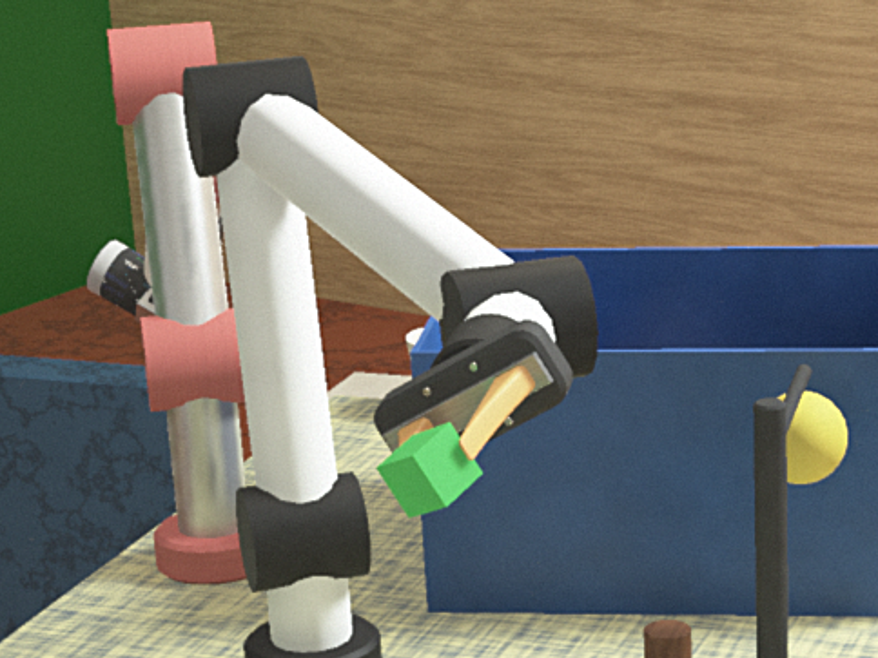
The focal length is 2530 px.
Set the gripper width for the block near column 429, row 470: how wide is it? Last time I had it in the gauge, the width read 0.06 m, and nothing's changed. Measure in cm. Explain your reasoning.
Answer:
Physical size = 6.0 cm (given)
No estimate is needed, so the answer is 6.0 cm.
